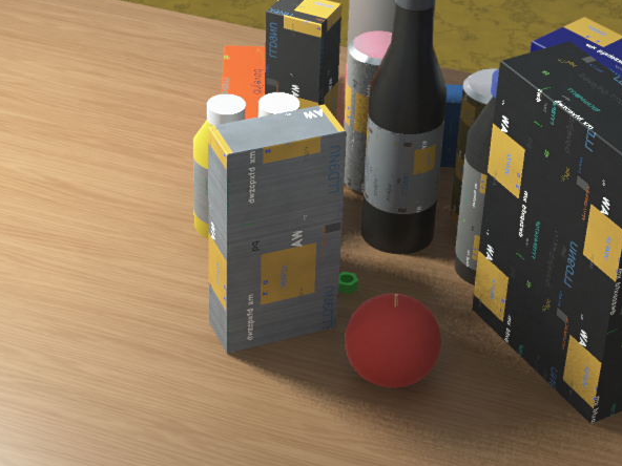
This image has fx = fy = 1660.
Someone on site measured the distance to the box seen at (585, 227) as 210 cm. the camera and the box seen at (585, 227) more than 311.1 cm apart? no
